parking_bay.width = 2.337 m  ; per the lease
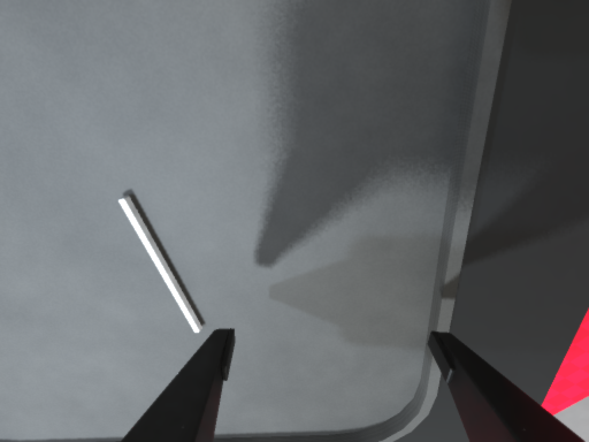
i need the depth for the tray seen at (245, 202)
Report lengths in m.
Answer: 0.105 m
